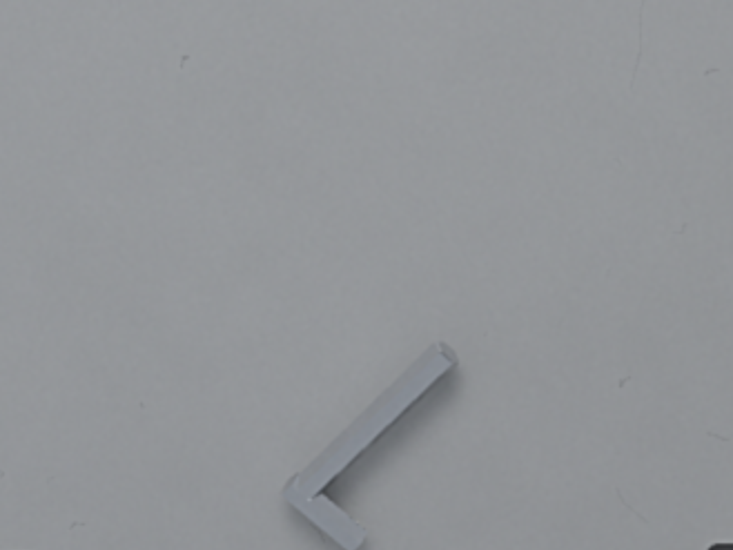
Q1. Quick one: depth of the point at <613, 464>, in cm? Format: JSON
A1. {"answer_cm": 20.5}

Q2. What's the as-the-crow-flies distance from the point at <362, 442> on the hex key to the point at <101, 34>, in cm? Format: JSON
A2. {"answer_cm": 8.9}

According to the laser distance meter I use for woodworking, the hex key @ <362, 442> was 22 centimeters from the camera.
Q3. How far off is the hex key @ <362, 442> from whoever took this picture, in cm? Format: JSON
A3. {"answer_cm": 22}

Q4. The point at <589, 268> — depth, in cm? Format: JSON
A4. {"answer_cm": 20.7}

